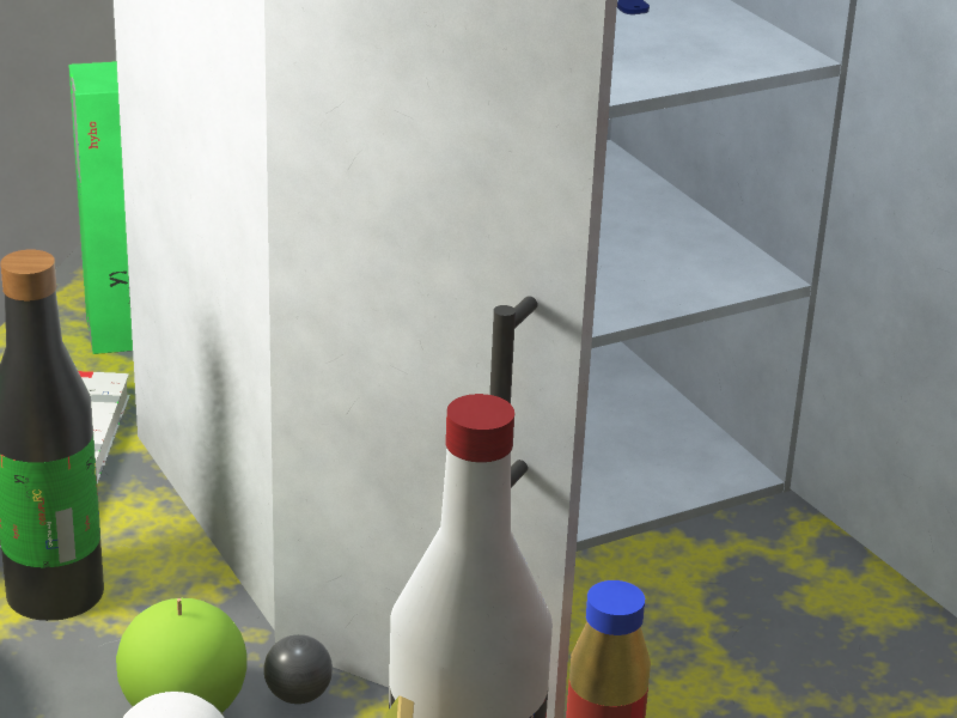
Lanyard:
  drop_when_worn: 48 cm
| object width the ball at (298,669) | 4 cm. |
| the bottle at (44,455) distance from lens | 118 cm. |
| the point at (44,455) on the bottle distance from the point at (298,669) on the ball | 19 cm. |
